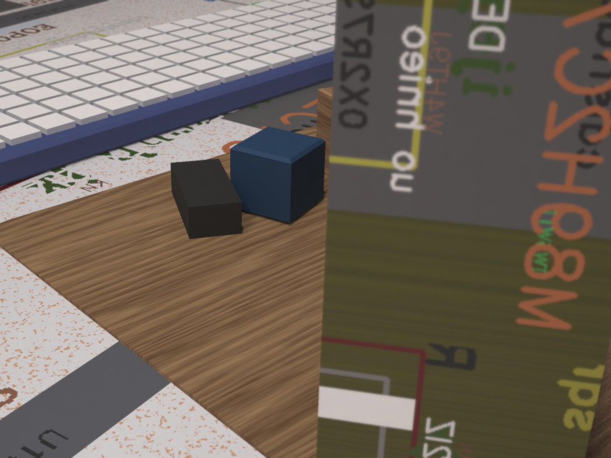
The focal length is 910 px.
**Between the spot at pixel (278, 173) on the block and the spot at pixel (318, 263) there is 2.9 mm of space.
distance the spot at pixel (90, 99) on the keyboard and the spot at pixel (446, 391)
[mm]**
Approximately 322 mm.

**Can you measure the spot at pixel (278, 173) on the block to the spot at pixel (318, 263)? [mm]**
2.9 mm can't be right. It looks like about 43 mm.

